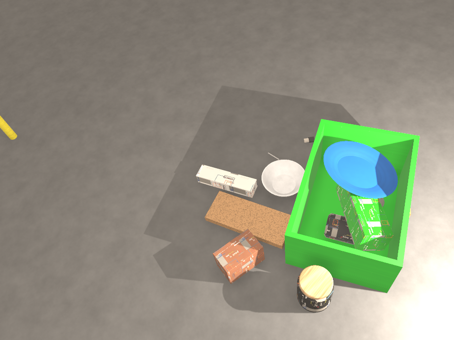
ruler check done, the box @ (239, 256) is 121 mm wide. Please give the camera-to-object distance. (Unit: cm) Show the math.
Real span = 12.1 cm (as stated)
Edges: (220, 269), (258, 241)
Span in pixels = √((258 − 220)² + (269 − 241)²) = 47 px
Focal length ≈ 390 px
Distance from the camera = focal length × real span / span in pixels = 390 × 12.1 / 47 = 100.4 cm
